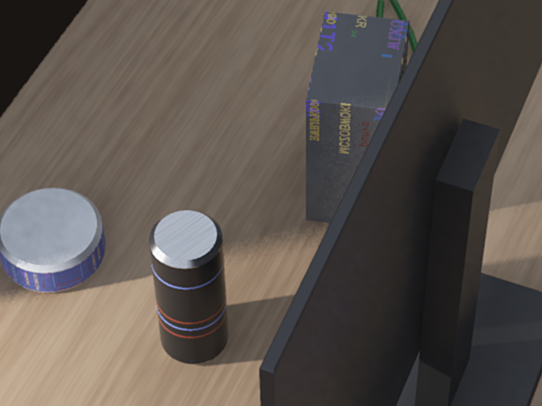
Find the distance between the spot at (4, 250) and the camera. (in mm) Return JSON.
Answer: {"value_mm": 1383}
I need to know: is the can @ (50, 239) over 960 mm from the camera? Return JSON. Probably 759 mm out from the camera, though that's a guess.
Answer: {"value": true}
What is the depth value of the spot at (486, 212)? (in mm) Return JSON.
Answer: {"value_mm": 1183}
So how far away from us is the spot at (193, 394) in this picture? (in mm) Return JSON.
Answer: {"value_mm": 1337}
